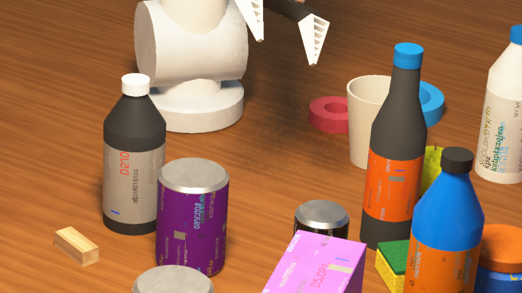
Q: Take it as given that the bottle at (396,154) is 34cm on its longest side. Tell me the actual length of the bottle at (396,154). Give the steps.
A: Real size ≈ 34.0 cm (given)
No estimate is needed, so the answer is 34.0 cm.
